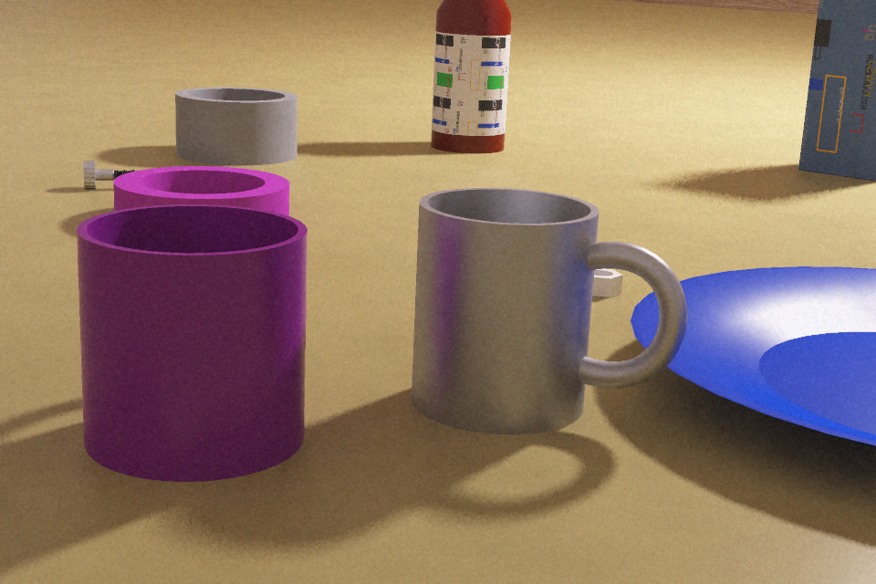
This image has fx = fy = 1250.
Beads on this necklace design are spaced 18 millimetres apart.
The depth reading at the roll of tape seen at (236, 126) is 948 millimetres.
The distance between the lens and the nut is 638 millimetres.
